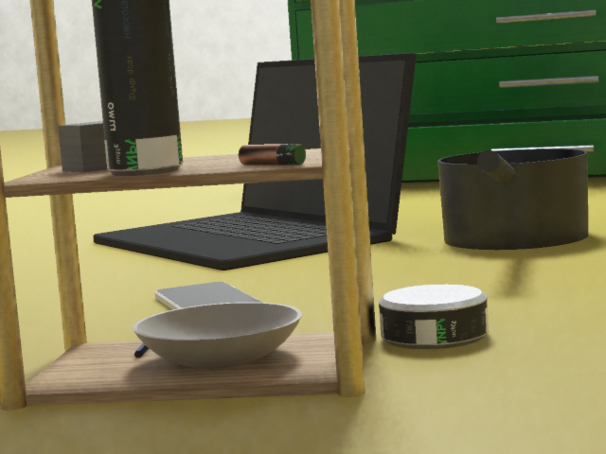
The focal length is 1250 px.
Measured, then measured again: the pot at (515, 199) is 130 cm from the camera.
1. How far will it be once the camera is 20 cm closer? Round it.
110 cm.
